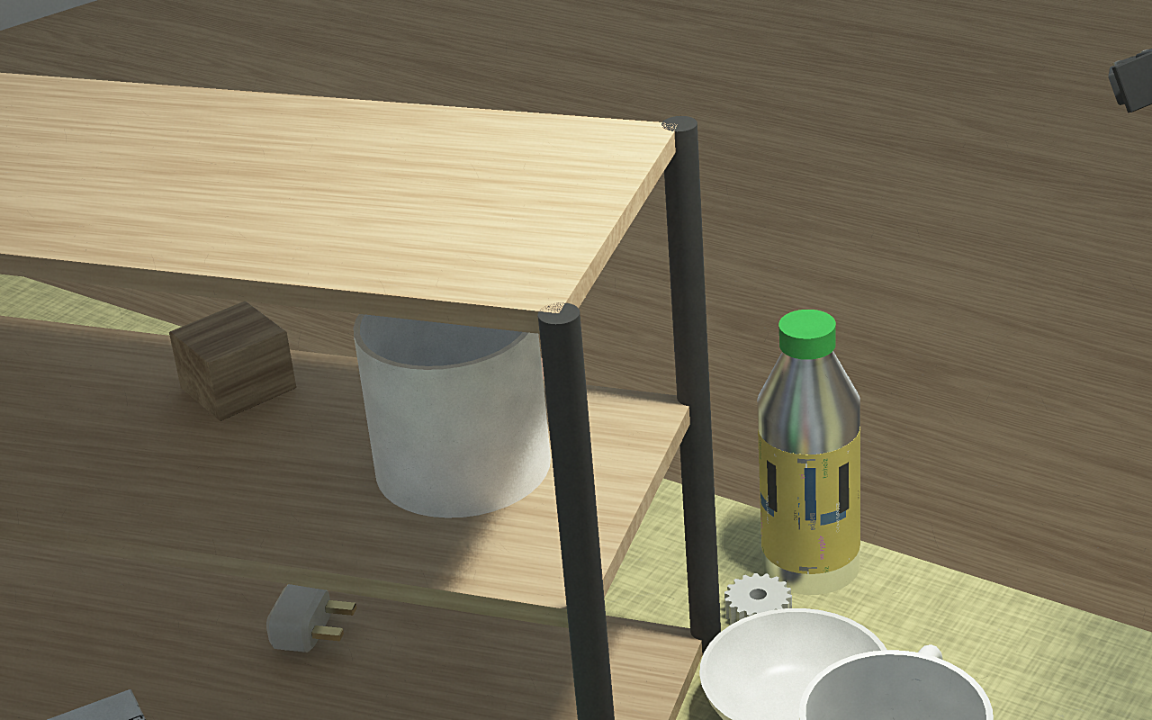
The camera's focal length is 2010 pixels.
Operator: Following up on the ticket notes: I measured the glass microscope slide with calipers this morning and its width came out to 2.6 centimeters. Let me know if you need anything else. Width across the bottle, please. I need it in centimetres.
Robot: 5.4 centimeters
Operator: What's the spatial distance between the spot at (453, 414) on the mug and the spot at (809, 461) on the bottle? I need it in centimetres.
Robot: 25 centimeters
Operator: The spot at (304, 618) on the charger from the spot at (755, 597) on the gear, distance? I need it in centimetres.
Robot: 24.9 centimeters
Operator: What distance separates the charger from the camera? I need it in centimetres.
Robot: 109.4 centimeters
